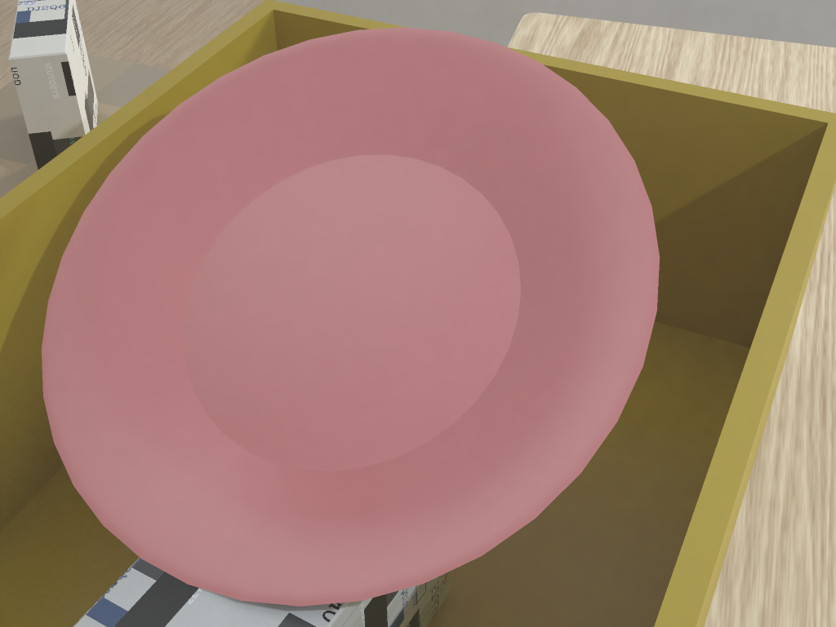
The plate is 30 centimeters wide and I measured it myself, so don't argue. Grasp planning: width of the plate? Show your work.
Physical size ≈ 30.0 cm (given)
No estimate is needed, so the answer is 30.0 cm.
